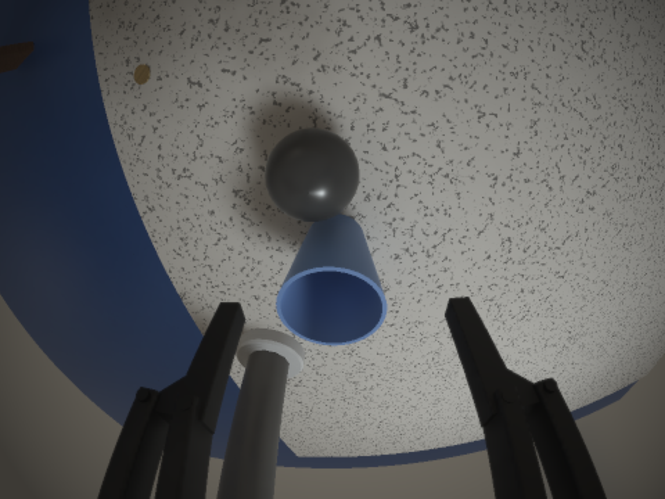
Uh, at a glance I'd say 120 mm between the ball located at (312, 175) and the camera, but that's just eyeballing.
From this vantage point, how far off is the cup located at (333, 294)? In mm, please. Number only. 246
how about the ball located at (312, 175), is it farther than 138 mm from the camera Yep
